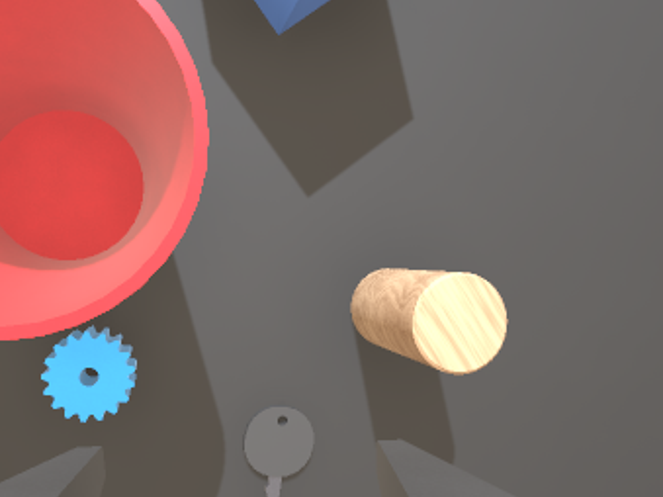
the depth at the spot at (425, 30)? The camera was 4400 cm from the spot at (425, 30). It looks closer to 27 cm, so I'd double-check that 4400 cm.
